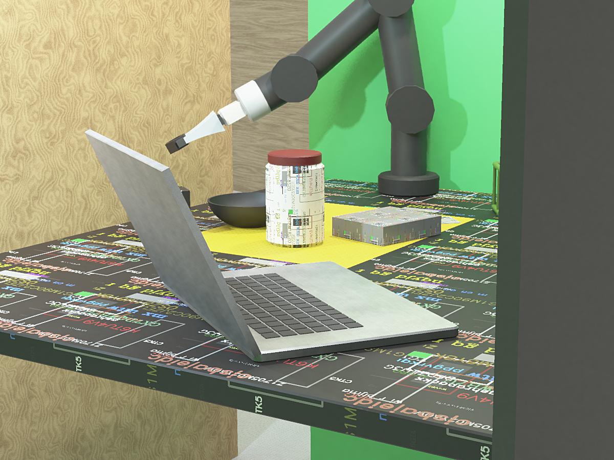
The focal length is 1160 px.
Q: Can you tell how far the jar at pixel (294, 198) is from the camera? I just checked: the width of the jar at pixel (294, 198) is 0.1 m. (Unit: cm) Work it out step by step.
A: Actual size = 10.0 cm, as given
Opposite edges: (266, 198), (324, 198)
Apparent size = 324 - 266 = 58 px
Depth = focal length · actual size / apparent size = 1160 · 10.0 / 58 = 200.0 cm
